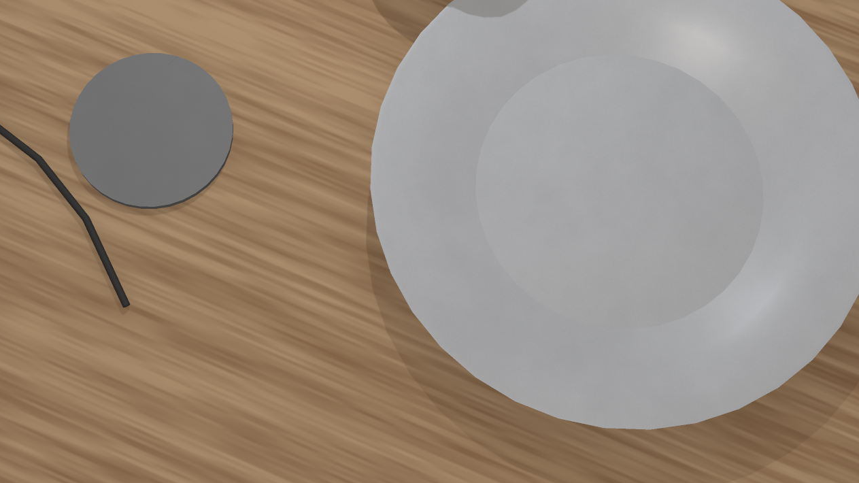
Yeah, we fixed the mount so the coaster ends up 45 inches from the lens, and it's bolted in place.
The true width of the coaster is 5 inches.
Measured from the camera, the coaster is 45 inches away.
